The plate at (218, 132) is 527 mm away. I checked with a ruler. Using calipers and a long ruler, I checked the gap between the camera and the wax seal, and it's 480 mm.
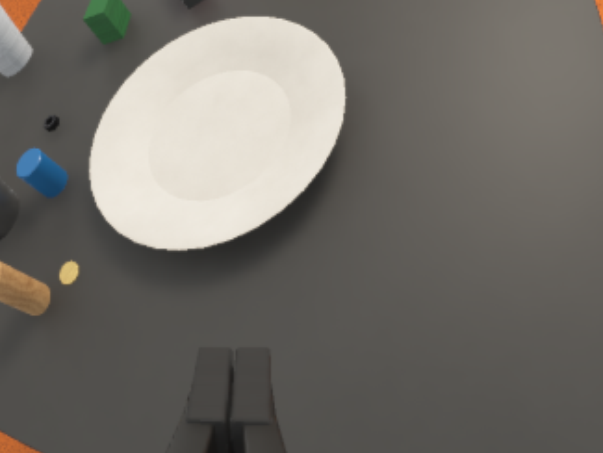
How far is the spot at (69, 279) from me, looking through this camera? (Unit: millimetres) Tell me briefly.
507 mm.
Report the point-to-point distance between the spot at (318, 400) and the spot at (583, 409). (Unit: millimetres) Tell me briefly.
It comes to 212 mm.
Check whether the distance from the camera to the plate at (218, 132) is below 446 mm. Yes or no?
No.
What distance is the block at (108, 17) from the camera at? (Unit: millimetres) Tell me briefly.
632 mm.
